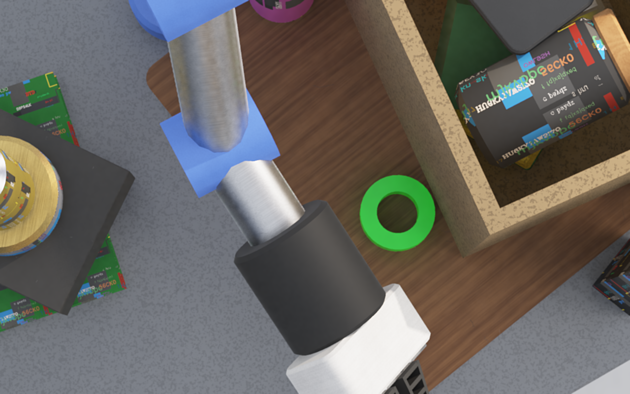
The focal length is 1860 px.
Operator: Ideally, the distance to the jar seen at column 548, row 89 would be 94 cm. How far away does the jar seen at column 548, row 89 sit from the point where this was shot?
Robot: Around 125.5 cm.
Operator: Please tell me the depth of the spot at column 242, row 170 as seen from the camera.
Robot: Roughly 119 cm from the viewpoint.
